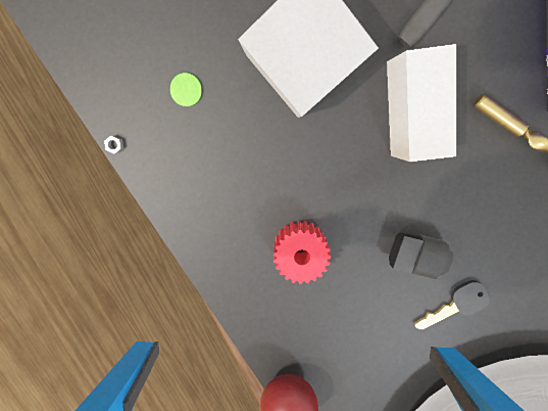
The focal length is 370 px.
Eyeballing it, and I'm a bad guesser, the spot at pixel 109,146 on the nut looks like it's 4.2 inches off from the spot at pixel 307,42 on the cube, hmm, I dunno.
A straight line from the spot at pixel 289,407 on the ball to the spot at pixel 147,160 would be 7.3 inches long.
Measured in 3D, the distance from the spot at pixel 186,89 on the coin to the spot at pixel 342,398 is 9.7 inches.
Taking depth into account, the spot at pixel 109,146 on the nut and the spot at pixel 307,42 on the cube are 5.5 inches apart.
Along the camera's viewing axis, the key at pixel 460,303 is 10.1 inches out.
